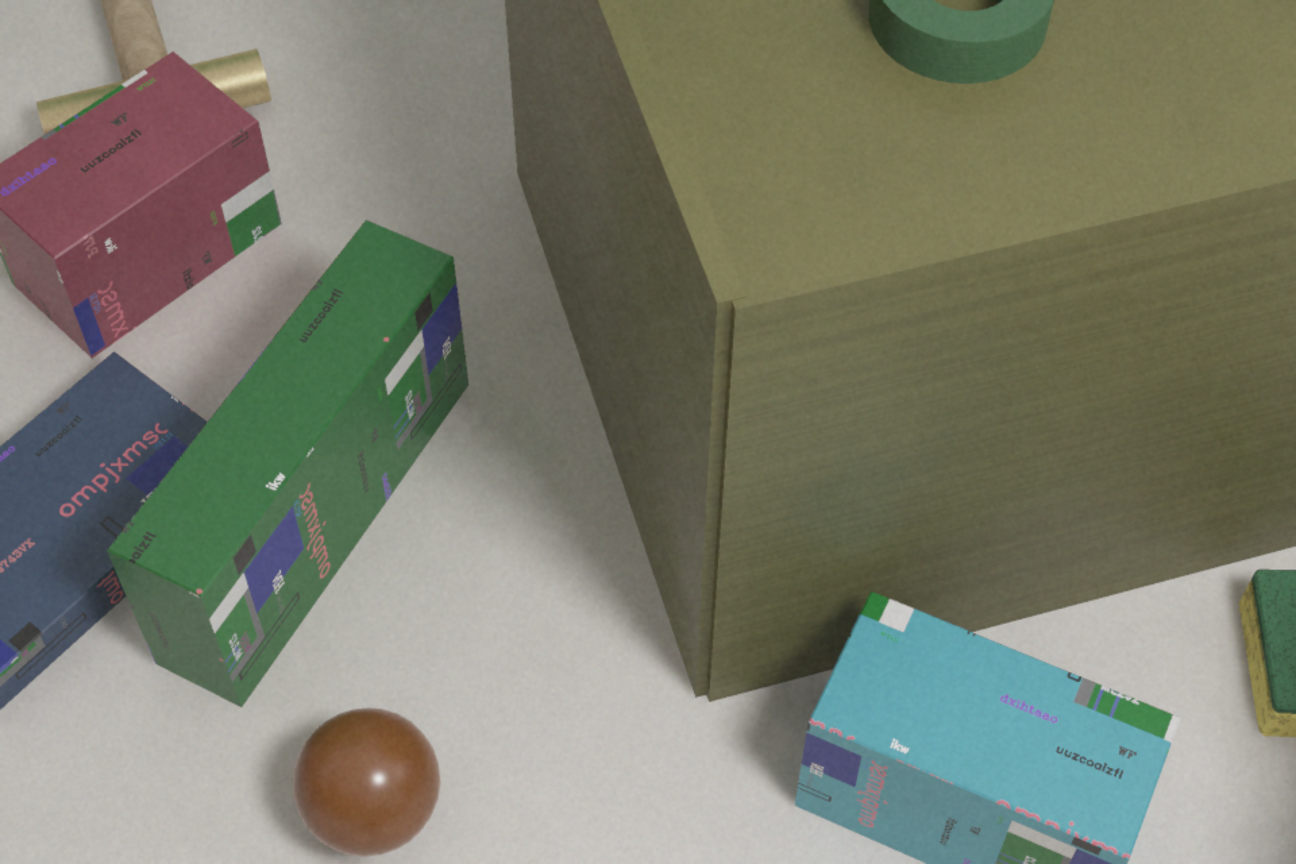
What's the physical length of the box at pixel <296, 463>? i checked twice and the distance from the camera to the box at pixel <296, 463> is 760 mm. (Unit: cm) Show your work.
Depth = 76.0 cm (your figure)
Opposite edges: (154, 657), (440, 251)
Size in the image = sqrt((440 - 154)^2 + (657 - 251)^2) = 497 px
Focal length ≈ 2020 px
Real size = depth * size in the image / focal length = 76.0 * 497 / 2020 = 18.7 cm
